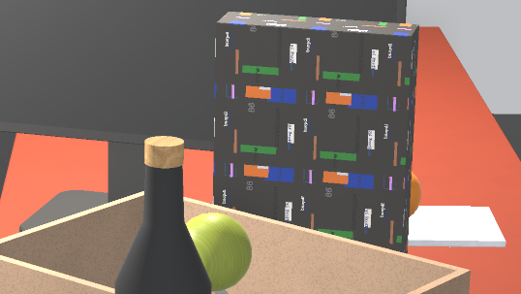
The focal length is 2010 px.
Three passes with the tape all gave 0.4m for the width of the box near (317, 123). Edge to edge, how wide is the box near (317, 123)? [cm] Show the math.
Real size = 40.0 cm (as stated)
No estimate is needed, so the answer is 40.0 cm.
